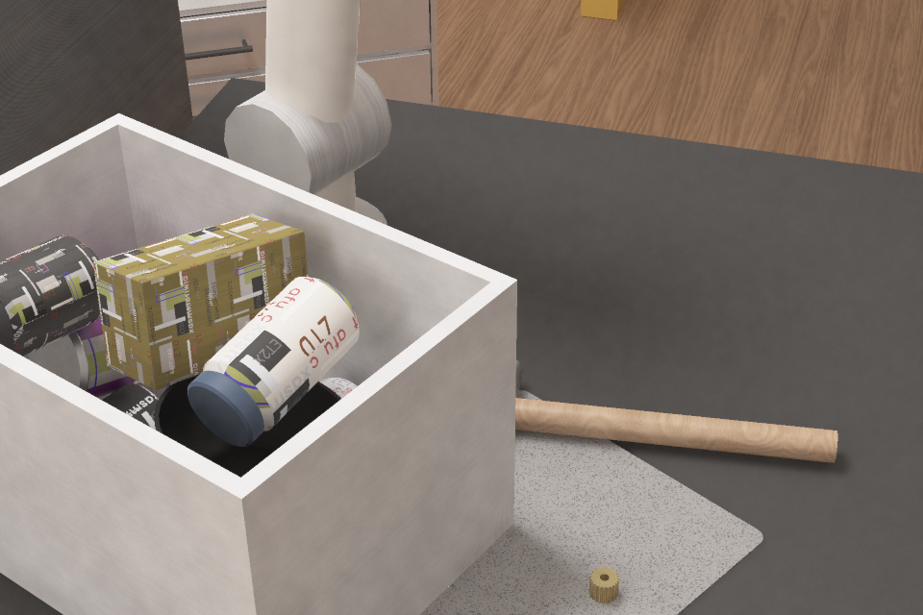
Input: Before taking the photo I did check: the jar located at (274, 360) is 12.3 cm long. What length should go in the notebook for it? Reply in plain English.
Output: The true length of the jar located at (274, 360), not its pixel size, is 12.3 cm.
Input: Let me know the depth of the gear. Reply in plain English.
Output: In camera coordinates, the gear has a depth of 107 cm.
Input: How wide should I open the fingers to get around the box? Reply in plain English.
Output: The box measures 8.5 cm across.
